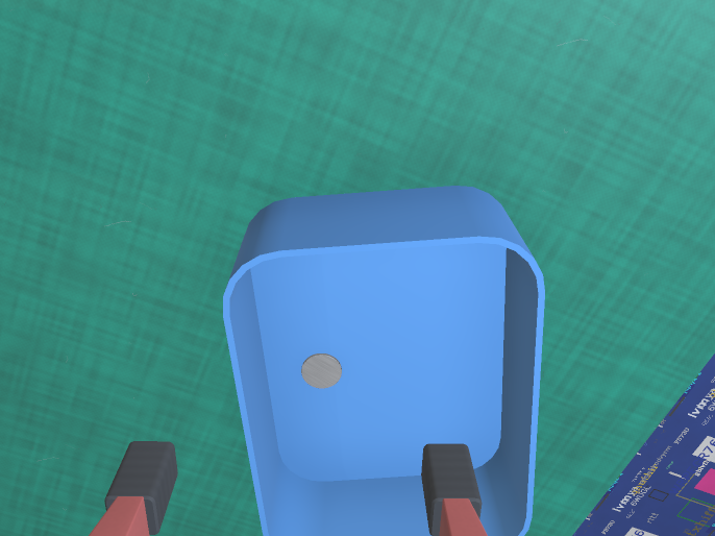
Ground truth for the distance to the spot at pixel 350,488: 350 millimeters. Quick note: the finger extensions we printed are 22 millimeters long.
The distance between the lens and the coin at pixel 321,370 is 323 millimeters.
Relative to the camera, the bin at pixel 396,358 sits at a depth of 323 millimeters.
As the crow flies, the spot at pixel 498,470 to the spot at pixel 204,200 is 198 millimeters.
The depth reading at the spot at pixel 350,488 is 350 millimeters.
